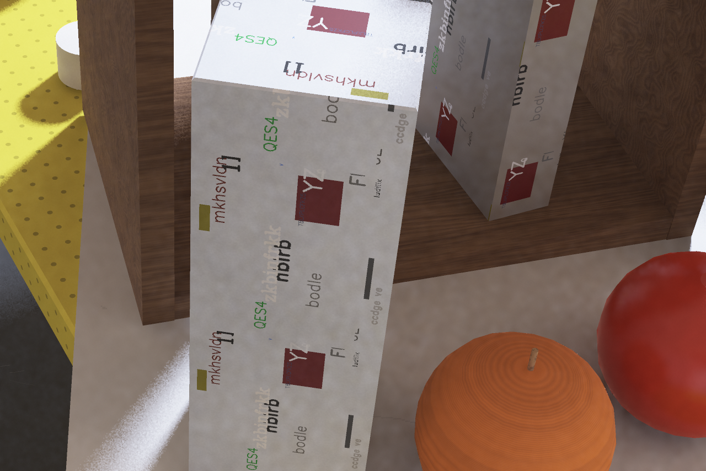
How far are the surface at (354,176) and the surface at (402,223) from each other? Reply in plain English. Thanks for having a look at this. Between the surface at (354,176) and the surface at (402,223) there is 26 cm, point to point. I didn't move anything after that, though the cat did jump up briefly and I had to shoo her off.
A straight line from the surface at (354,176) to the surface at (402,223) would be 26 cm long.
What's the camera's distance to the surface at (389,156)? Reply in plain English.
The depth of the surface at (389,156) is 50.2 cm.
